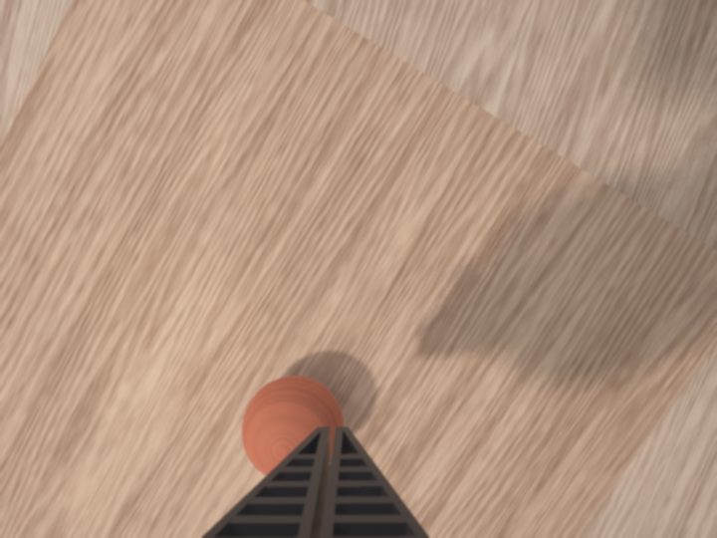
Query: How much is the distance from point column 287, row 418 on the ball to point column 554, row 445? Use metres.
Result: 0.125
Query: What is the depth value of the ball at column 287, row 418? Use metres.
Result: 0.181
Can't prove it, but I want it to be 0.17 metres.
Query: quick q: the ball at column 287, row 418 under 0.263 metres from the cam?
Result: yes
